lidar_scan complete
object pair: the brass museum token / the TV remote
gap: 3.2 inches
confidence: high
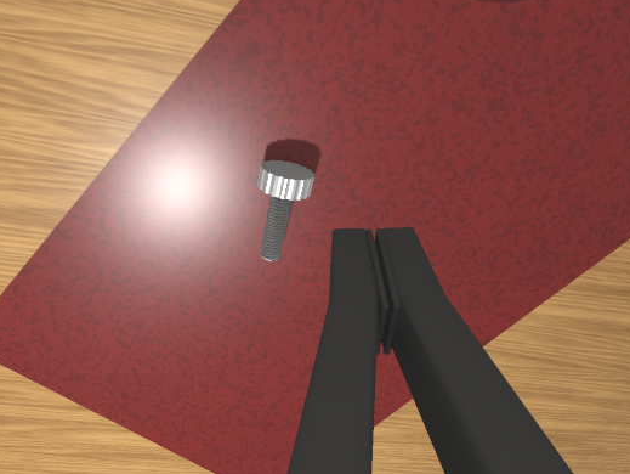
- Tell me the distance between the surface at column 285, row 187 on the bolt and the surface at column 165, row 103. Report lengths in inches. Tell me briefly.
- About 2.9 inches, straight-line.
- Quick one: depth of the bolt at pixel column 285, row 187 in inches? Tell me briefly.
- It's about 8.6 inches away.
